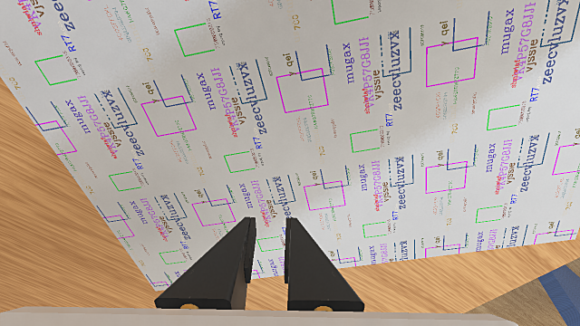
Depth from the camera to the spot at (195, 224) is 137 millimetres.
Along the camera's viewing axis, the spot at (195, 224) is 137 millimetres out.
